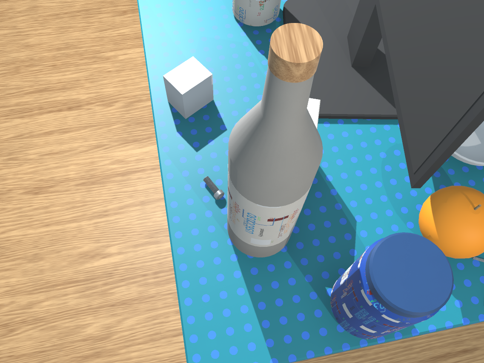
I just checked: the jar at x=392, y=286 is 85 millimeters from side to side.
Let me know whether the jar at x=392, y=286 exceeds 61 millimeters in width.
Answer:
Yes.
